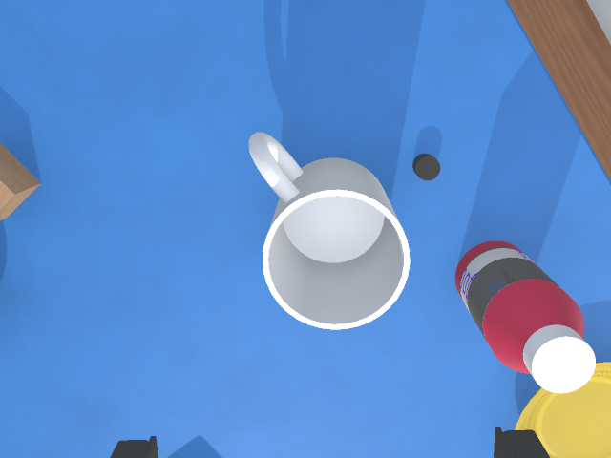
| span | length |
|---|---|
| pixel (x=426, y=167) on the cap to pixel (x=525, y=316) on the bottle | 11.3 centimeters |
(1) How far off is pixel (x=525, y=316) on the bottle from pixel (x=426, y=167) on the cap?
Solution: 11.3 centimeters
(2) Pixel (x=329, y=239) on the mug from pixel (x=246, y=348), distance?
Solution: 10 centimeters
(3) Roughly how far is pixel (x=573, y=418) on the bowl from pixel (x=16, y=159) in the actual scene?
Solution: 42.1 centimeters
